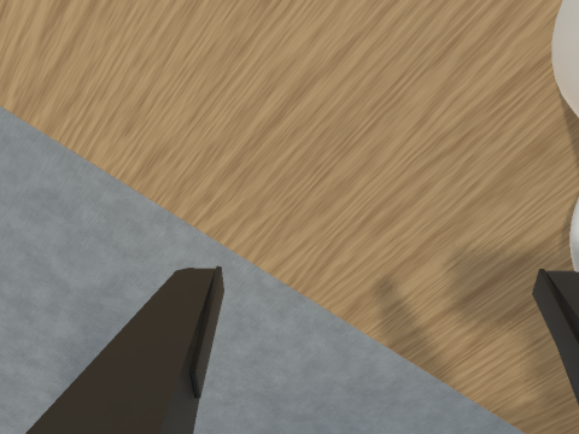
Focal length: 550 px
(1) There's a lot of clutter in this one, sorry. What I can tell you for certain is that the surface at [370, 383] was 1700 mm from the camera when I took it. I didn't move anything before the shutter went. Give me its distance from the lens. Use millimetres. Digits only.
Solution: 1700
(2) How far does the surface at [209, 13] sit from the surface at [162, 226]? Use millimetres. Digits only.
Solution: 1268
